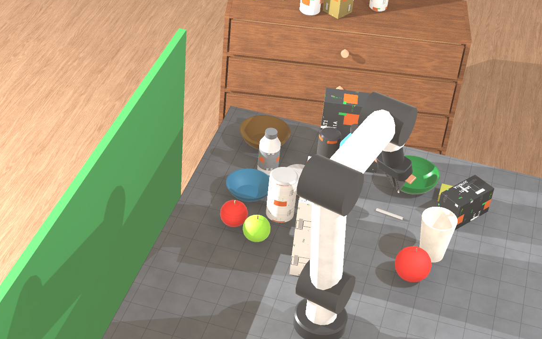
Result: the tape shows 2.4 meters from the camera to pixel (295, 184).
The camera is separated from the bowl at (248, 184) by 2.55 meters.
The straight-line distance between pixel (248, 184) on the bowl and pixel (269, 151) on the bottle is 0.09 meters.
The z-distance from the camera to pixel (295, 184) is 2.4 meters.
